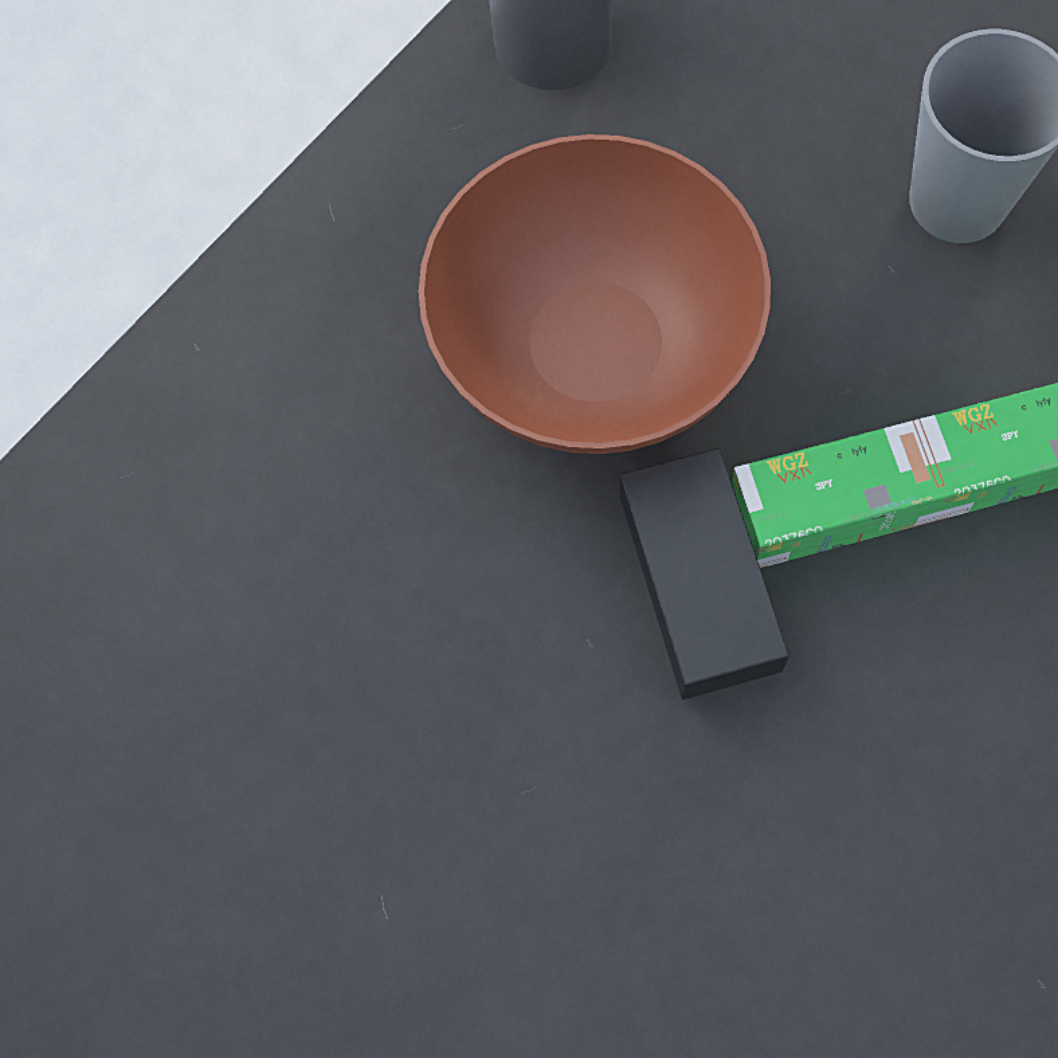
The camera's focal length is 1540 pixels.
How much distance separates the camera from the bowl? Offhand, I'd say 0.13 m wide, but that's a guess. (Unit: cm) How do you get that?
Physical size: about 18.2 cm
Edges: (476, 174), (712, 409)
Apparent size = sqrt((712 - 476)^2 + (409 - 174)^2) = 333 px
Depth = focal length * physical size / apparent size = 1540 * 18.2 / 333 = 84.2 cm
